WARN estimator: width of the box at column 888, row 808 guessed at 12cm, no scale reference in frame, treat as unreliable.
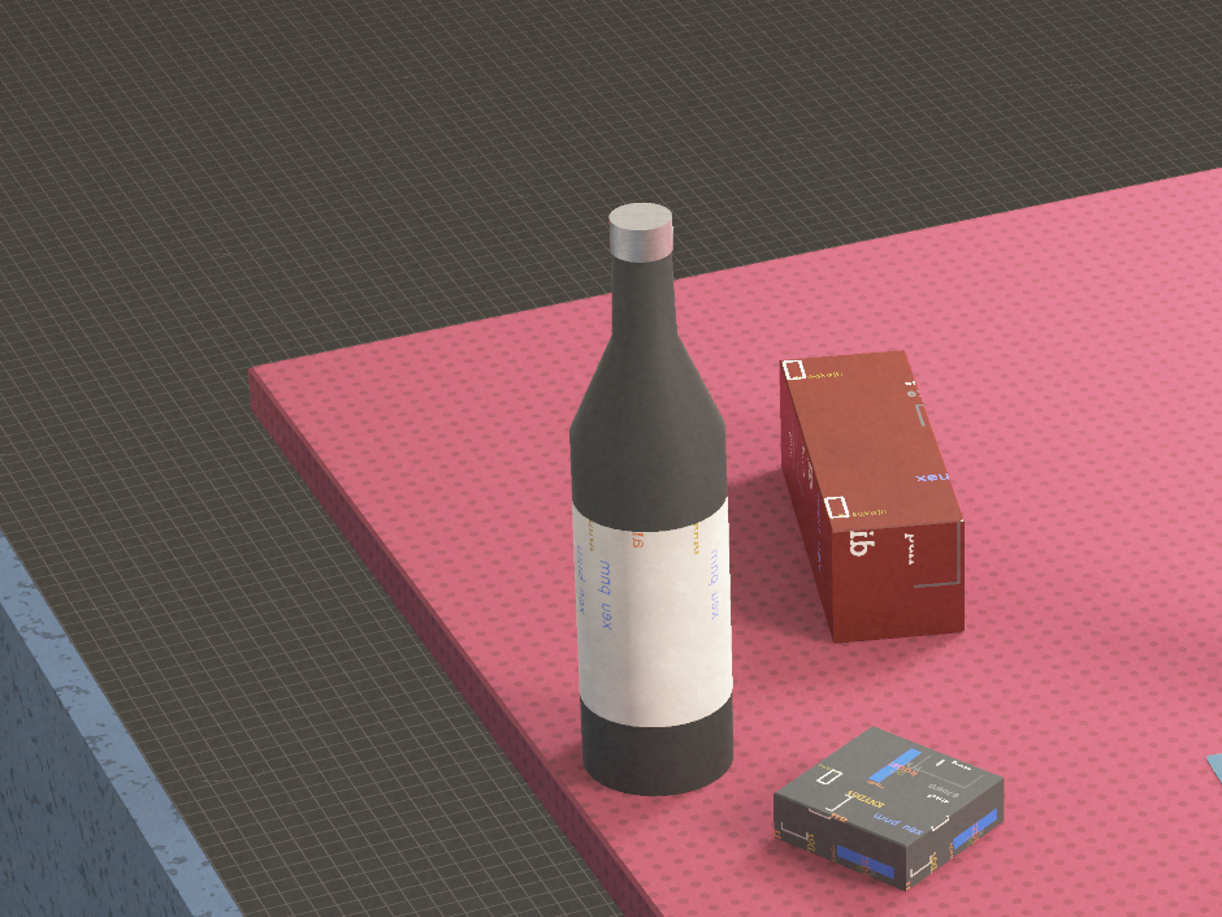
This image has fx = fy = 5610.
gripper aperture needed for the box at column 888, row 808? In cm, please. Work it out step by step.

Distance from the camera ≈ 273.7 cm
Edge pixels: (803, 773), (974, 842)
Size in pixels = √((974 − 803)² + (842 − 773)²) = 184 px
Actual size = distance from the camera × size in pixels ÷ focal length = 273.7 × 184 ÷ 5610 = 9.0 cm
